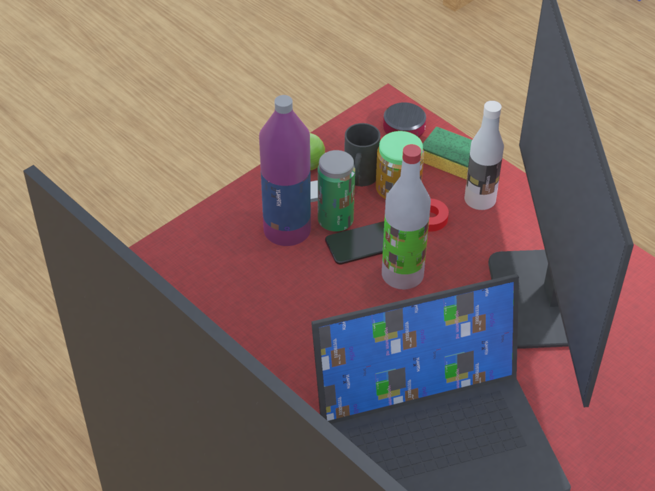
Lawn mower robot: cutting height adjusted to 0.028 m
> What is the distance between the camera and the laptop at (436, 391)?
1.98 m.
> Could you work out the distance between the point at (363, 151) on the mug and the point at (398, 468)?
0.65 m.
